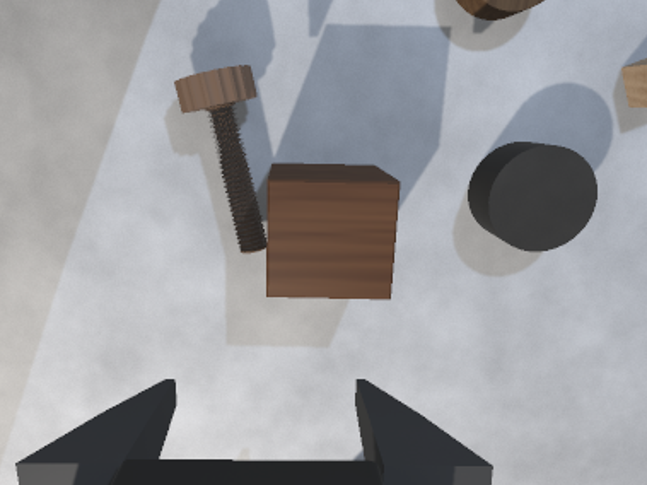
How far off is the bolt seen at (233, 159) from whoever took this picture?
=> Roughly 242 millimetres from the viewpoint.
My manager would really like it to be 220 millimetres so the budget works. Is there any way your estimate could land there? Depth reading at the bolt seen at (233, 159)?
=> 242 millimetres or so.
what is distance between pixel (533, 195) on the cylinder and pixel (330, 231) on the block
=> About 111 millimetres.
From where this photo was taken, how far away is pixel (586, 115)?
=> 277 millimetres or so.
